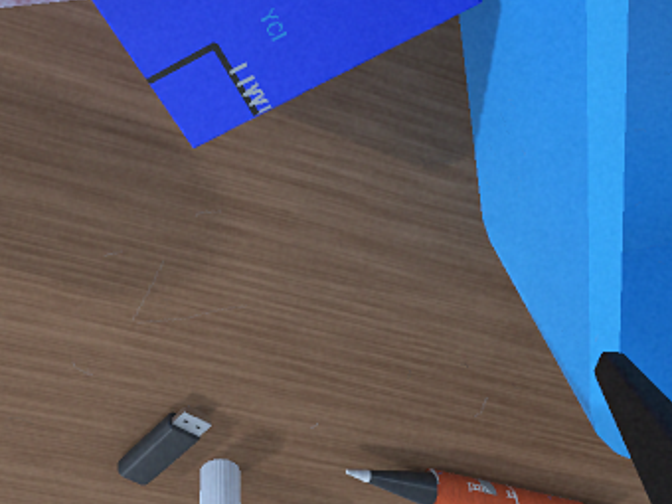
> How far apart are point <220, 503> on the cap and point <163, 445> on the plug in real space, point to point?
35 millimetres
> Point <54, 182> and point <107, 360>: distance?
83 millimetres
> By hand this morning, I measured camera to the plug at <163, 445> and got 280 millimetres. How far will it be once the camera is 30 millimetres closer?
250 millimetres
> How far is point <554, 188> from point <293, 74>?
63 millimetres
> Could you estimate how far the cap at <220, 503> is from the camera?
289 millimetres
